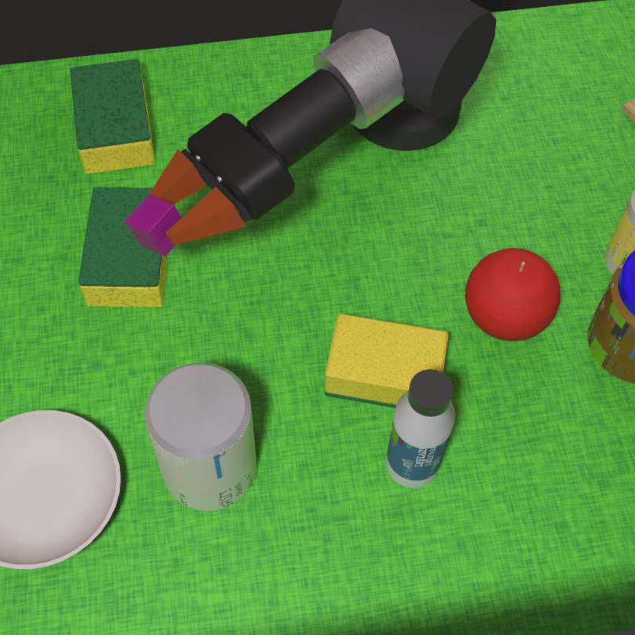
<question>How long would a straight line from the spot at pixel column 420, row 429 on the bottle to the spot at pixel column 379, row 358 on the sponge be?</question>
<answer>around 4.4 inches</answer>
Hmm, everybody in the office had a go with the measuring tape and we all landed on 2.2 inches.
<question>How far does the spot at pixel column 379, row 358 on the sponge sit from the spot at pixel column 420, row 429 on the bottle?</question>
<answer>2.2 inches</answer>
